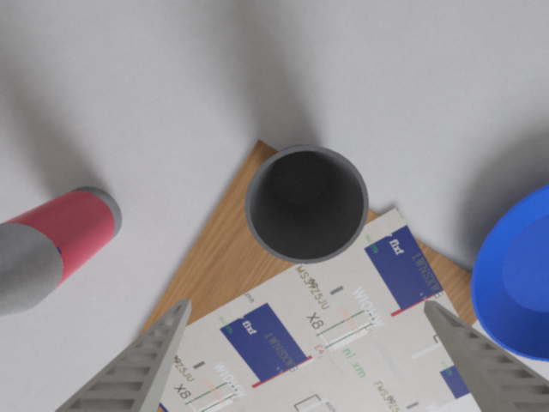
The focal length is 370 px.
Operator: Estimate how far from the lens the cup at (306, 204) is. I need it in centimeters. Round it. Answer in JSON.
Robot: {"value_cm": 30}
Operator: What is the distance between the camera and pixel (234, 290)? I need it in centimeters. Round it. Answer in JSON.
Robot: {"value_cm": 33}
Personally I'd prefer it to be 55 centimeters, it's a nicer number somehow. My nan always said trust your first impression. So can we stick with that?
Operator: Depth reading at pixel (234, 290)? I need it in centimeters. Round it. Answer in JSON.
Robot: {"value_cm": 33}
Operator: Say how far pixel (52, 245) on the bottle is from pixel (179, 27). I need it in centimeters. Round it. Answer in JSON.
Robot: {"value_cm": 17}
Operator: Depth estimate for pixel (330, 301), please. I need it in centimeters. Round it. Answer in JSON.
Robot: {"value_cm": 33}
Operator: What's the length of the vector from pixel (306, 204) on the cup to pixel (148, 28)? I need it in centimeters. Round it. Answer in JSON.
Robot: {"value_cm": 18}
